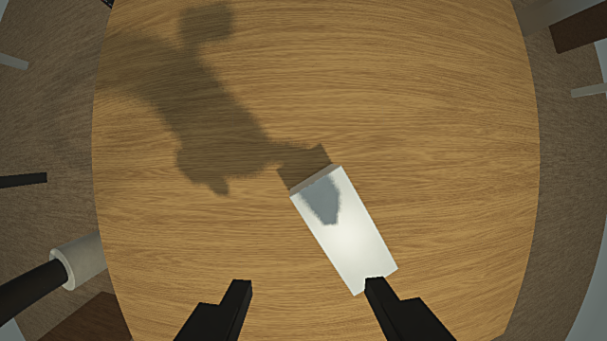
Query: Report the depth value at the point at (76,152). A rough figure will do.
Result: 1.08 m
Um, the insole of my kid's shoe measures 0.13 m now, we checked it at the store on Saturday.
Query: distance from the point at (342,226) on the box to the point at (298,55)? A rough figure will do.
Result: 0.22 m
